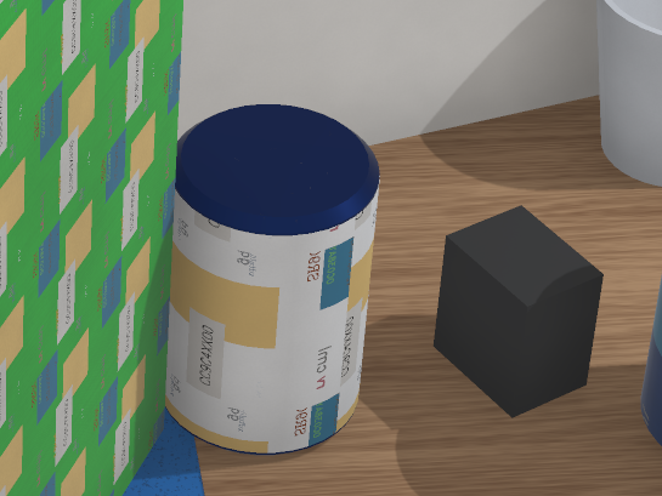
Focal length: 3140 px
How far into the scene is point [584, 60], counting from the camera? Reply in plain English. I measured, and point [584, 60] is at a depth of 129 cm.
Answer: From what you told me, 129 cm.
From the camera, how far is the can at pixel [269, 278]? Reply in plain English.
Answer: The camera is 106.1 cm from the can at pixel [269, 278].
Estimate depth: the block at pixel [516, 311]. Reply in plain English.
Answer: 111.6 cm.
